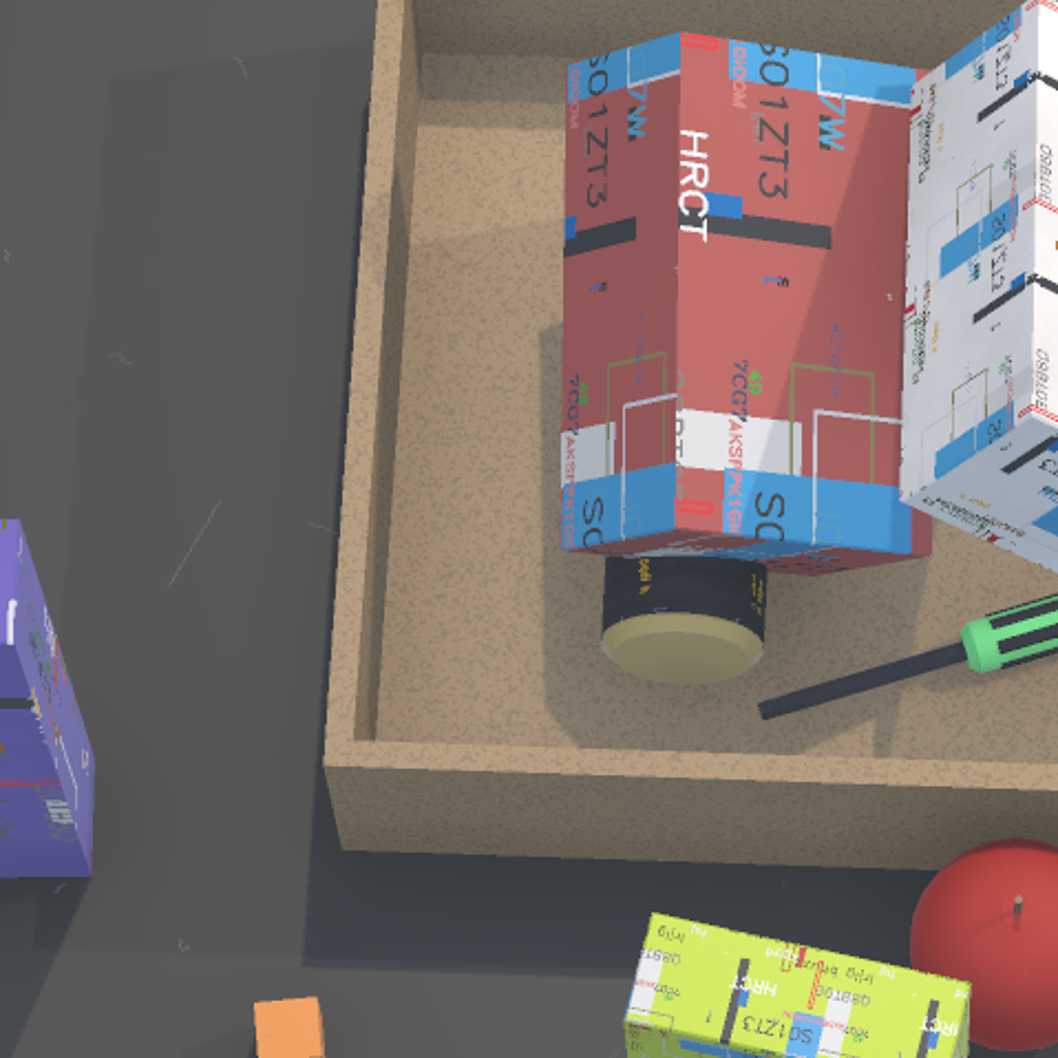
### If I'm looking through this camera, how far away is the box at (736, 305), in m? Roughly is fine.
It's 2m away.

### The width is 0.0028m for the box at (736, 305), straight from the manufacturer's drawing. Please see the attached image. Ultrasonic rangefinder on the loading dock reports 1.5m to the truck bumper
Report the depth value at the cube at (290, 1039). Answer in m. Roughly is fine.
That's 2.1m.

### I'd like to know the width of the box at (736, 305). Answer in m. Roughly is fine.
It looks closer to 0.1m, so I'd double-check that 0.0028m.

